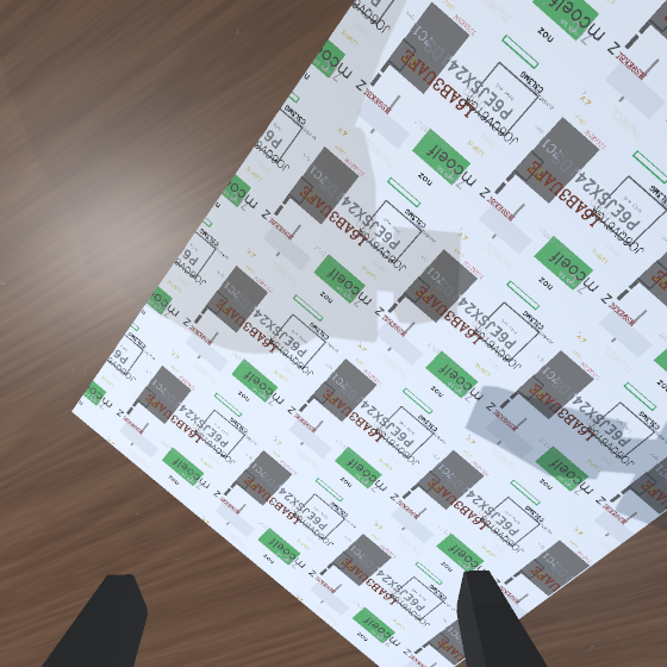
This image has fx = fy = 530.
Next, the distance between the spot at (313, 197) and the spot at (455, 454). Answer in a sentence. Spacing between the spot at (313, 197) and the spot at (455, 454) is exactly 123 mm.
I get 123 mm.
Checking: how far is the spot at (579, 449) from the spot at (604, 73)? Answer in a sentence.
It comes to 141 mm.
